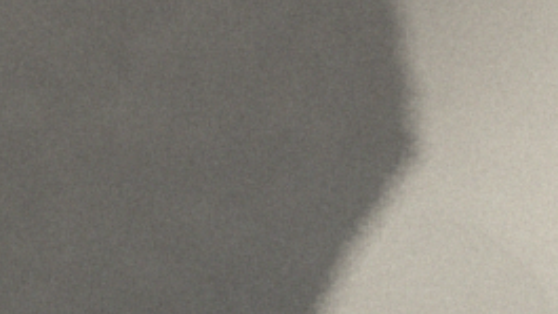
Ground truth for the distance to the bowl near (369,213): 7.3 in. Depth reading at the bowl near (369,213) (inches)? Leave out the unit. 7.3
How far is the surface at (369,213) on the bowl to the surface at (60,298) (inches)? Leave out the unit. 2.4
